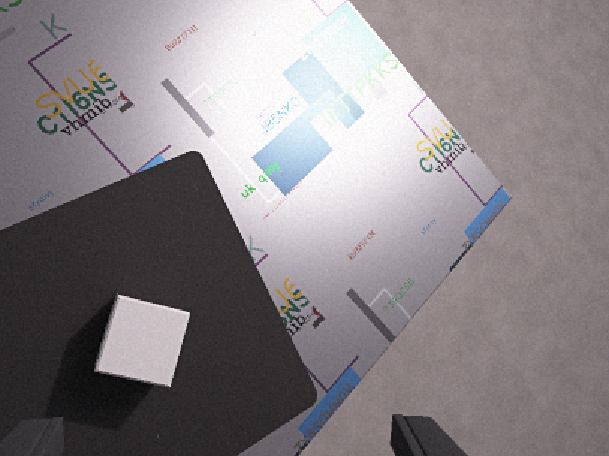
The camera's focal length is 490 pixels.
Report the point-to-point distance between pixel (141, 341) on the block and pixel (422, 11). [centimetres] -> It's about 136 centimetres.
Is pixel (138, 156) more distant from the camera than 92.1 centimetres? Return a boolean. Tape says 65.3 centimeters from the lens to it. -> False
